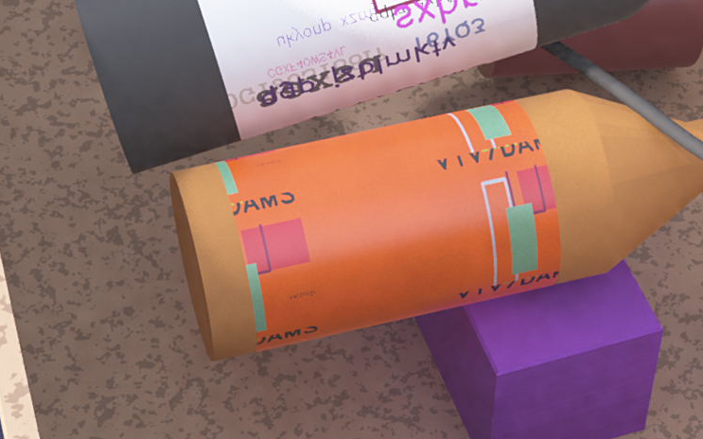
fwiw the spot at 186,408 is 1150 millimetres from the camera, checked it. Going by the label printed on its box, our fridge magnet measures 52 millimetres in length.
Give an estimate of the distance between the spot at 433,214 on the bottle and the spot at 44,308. About 277 millimetres.
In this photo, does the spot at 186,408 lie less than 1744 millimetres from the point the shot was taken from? Yes.
